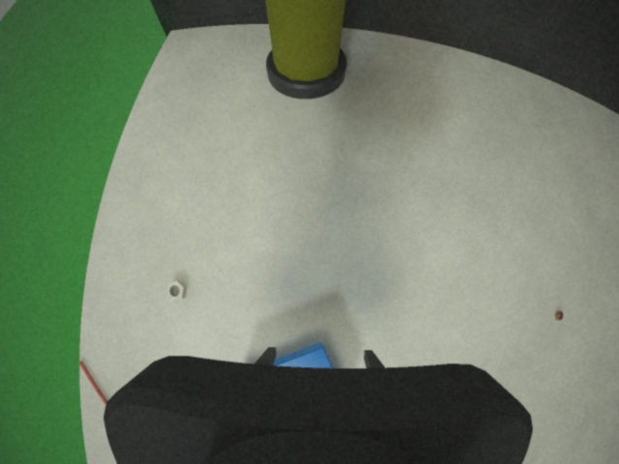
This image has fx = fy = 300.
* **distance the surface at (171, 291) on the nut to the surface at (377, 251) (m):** 0.189
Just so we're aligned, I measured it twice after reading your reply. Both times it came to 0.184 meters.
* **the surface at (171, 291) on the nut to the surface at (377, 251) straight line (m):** 0.184
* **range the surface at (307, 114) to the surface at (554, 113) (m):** 0.346
